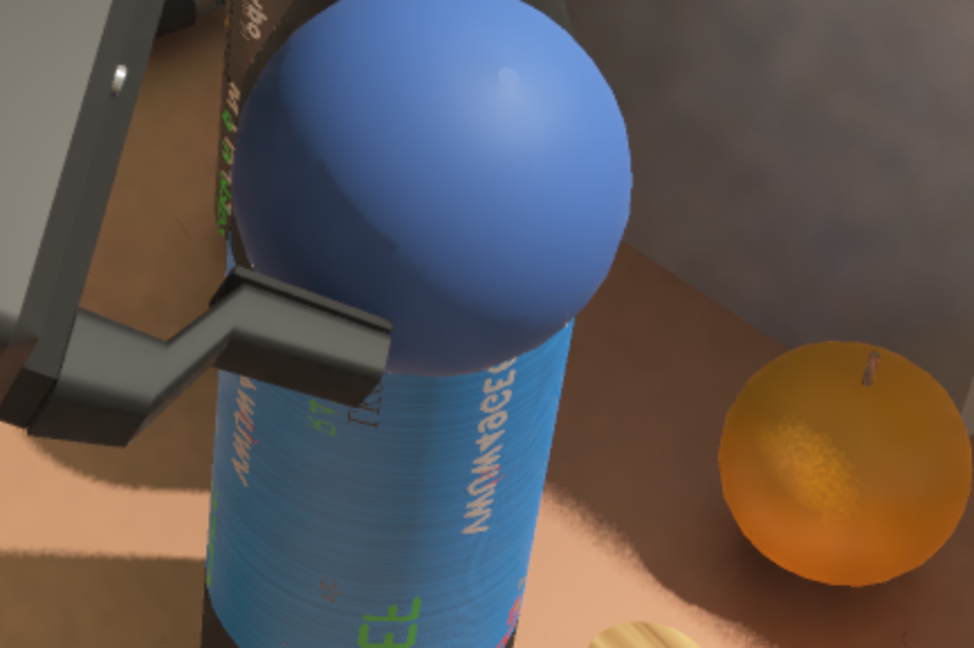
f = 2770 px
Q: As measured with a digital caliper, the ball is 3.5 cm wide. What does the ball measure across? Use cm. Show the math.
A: True size ~ 3.5 cm (given)
Answer: 3.5 cm
